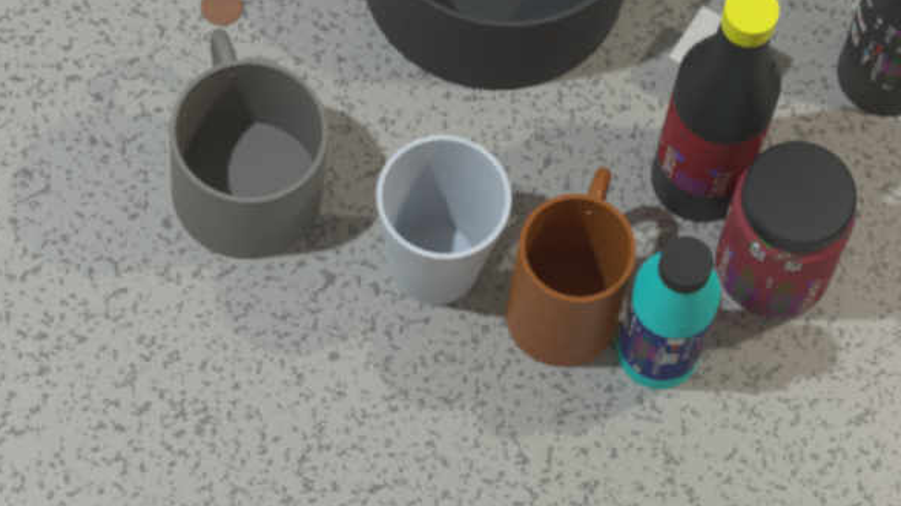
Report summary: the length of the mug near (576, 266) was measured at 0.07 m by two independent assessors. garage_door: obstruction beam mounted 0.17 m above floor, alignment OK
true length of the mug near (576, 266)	0.07 m.
